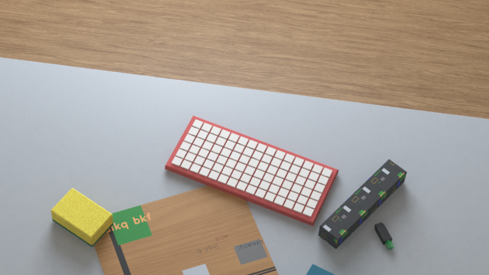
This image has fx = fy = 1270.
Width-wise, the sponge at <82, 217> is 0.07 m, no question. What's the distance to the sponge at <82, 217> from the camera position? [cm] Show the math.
Real size ≈ 7.0 cm (from the question)
Endpoints: (71, 232), (92, 201)
Apparent size = sqrt((92 - 71)^2 + (232 - 201)^2) = 37 px
Distance from the camera = focal length * real size / apparent size = 1270 * 7.0 / 37 = 240.3 cm
